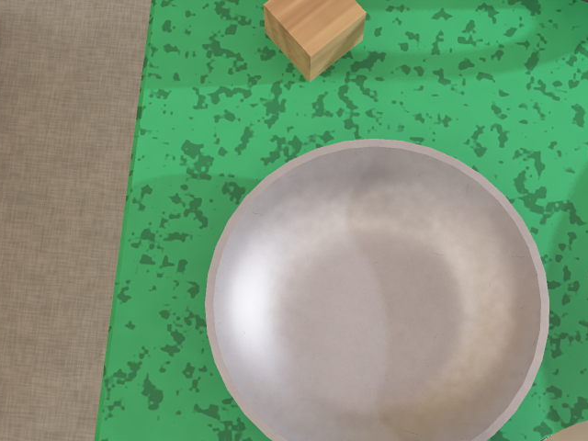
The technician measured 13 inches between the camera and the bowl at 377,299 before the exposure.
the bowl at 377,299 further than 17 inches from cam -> no
